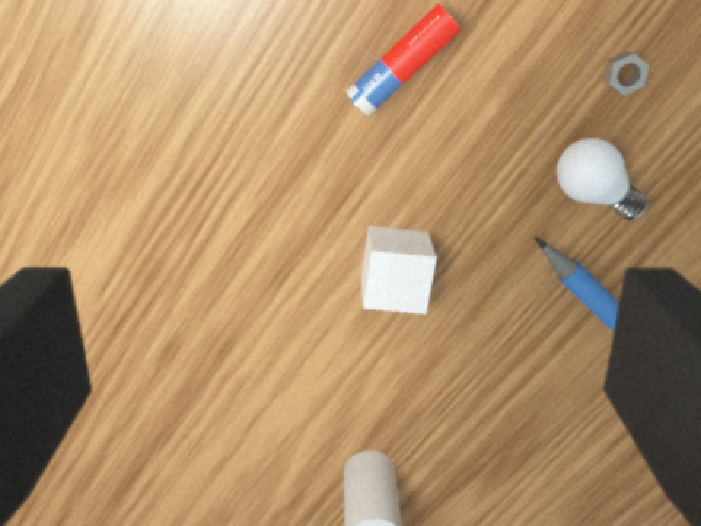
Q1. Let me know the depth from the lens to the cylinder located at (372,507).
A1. 0.42 meters, roughly.

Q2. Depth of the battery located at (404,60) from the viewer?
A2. Close to 0.33 meters.

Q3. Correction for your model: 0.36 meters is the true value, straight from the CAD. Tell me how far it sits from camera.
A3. 0.36 meters from the camera.

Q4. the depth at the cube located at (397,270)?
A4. It's 0.4 meters away.

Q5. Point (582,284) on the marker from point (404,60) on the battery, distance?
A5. Straight line: 0.19 meters.

